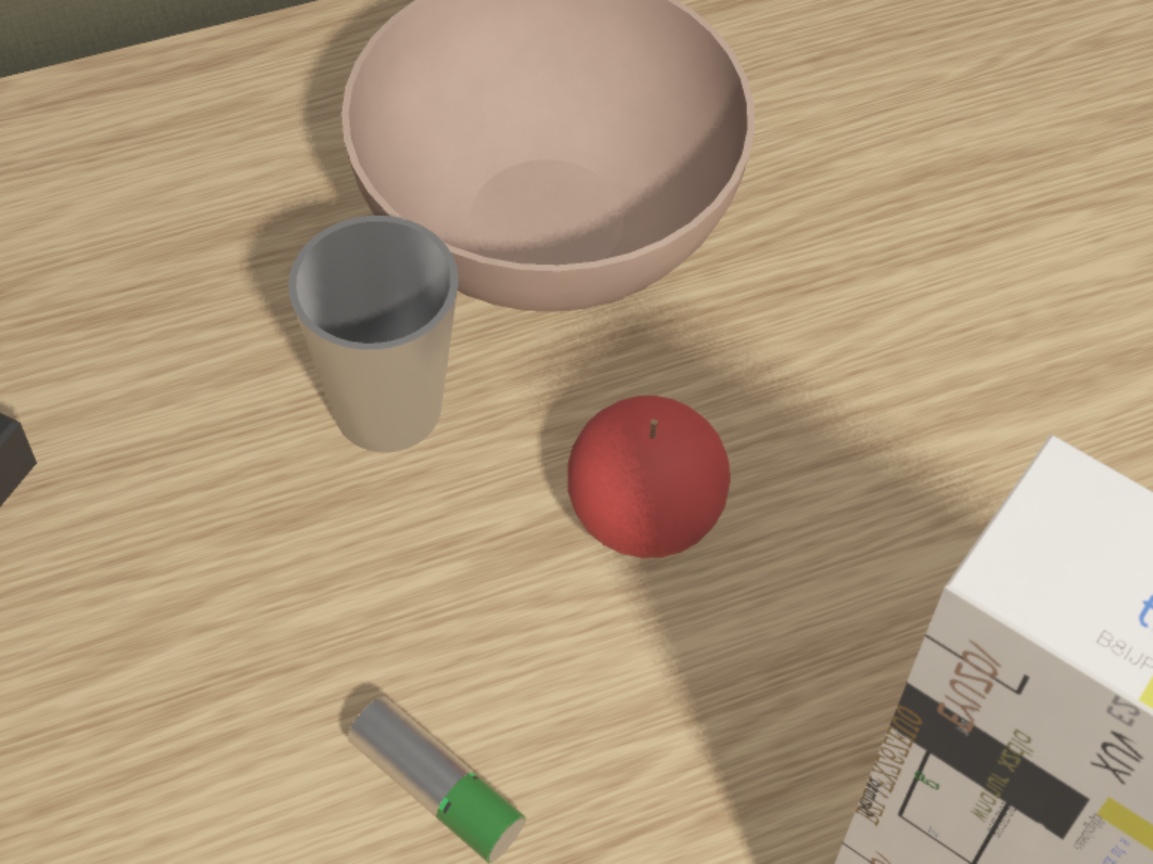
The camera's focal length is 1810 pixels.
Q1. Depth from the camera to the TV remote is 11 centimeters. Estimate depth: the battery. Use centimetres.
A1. Around 64.9 centimetres.

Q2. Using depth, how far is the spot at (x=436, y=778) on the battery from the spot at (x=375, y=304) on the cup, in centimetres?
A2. Roughly 20 centimetres.

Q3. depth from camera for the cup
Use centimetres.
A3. It's 74.7 centimetres away.

